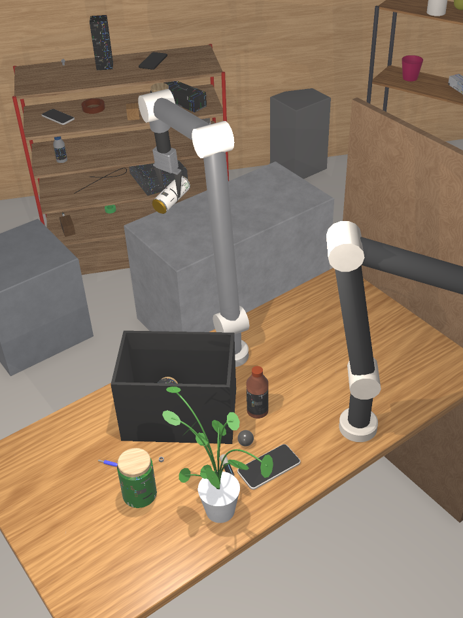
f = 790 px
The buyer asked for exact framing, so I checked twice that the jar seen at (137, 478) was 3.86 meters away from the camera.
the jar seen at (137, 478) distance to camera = 3.86 meters
